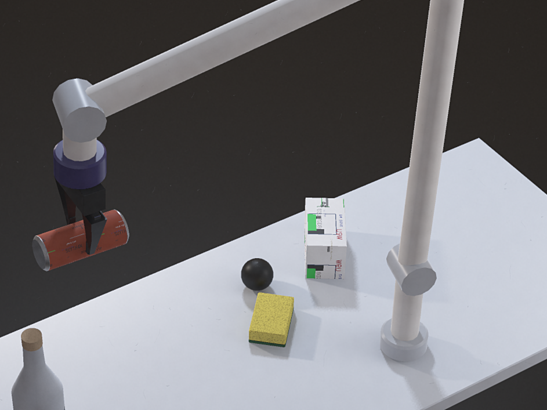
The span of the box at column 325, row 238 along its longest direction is 15cm.
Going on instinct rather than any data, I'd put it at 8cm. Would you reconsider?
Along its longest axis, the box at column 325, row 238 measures 15cm.
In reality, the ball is 5cm wide.
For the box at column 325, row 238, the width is 7cm.
